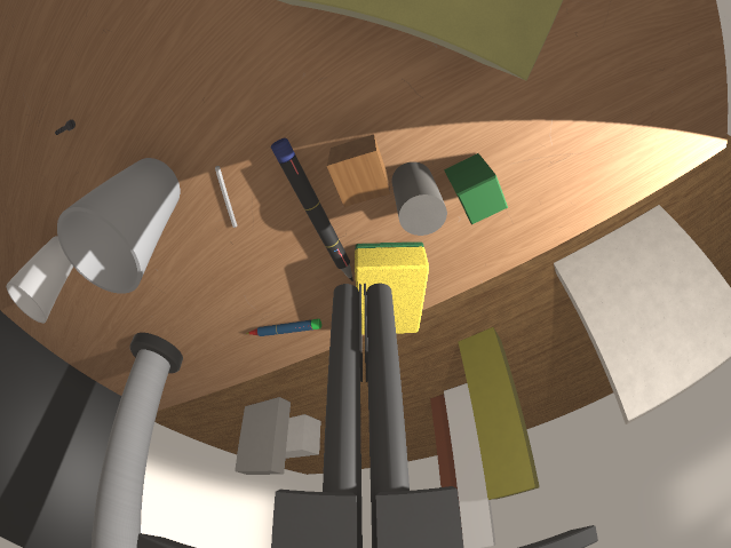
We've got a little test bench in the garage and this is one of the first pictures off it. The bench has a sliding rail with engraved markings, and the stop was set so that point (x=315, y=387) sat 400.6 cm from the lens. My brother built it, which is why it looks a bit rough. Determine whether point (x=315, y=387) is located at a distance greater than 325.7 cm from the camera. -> yes
